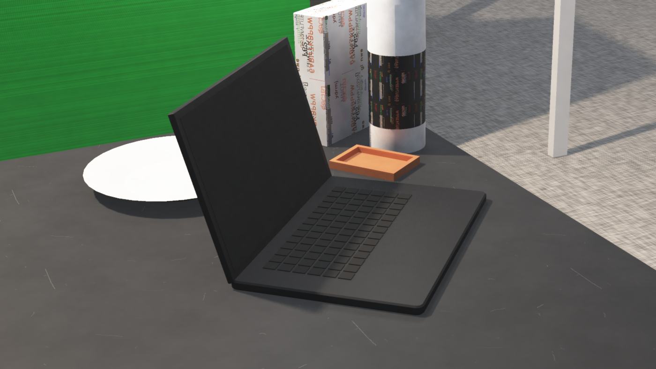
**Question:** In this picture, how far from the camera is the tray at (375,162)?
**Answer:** 1.63 metres

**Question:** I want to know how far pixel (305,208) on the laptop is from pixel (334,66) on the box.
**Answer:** 0.31 metres

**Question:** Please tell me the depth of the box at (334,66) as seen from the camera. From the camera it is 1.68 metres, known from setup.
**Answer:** 1.68 metres

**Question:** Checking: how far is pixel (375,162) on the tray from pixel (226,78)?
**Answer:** 0.37 metres

